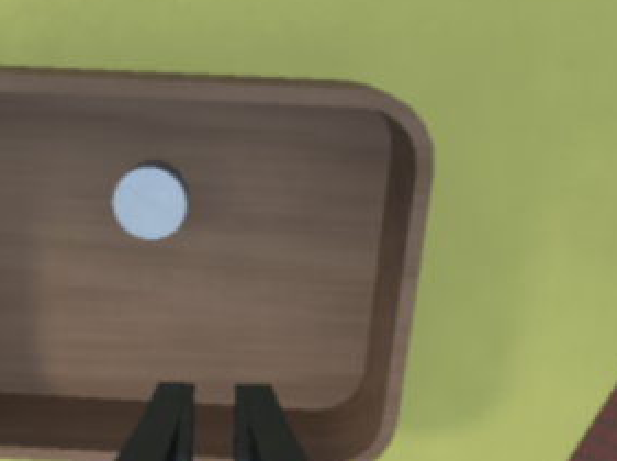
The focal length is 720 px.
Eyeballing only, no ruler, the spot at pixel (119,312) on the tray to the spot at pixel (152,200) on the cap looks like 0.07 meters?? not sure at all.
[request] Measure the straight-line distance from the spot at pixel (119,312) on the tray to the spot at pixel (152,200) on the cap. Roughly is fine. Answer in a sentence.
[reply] I get 0.05 meters.
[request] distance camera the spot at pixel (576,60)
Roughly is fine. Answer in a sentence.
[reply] The spot at pixel (576,60) sits about 0.27 meters away.
